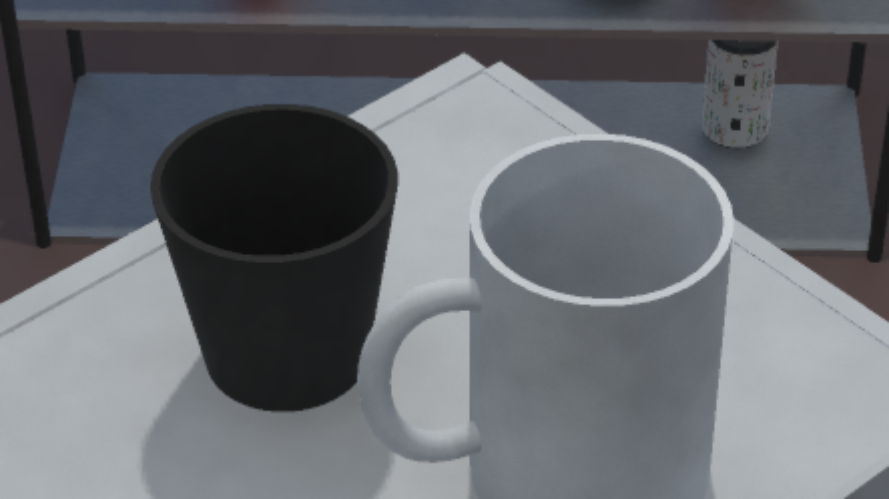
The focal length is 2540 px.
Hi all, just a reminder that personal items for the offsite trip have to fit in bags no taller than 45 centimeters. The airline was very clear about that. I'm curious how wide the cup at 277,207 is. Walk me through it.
Distance: about 79.4 cm
Opposite edges: (180, 289), (390, 220)
Apparent size = sqrt((390 - 180)^2 + (289 - 220)^2) = 221 px
Real size = distance * apparent size / focal length = 79.4 * 221 / 2540 = 6.9 cm
